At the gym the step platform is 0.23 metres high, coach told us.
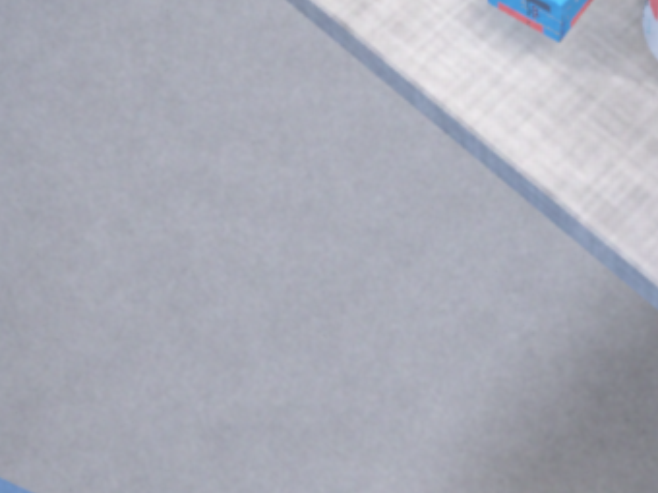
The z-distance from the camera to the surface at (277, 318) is 1.49 metres.
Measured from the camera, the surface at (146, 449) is 1.45 metres away.
